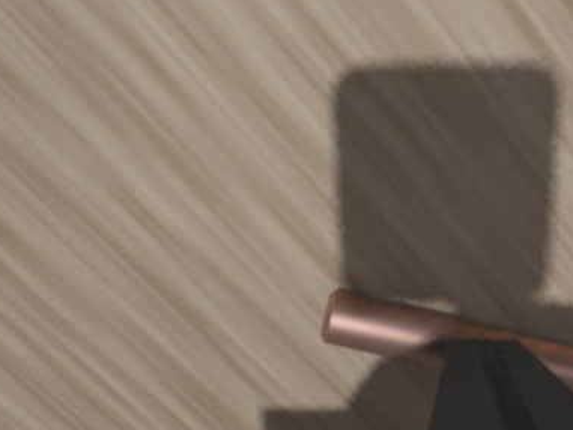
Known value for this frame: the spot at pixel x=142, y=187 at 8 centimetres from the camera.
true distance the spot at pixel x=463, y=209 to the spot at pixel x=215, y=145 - 3 centimetres.
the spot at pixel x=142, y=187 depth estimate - 8 centimetres.
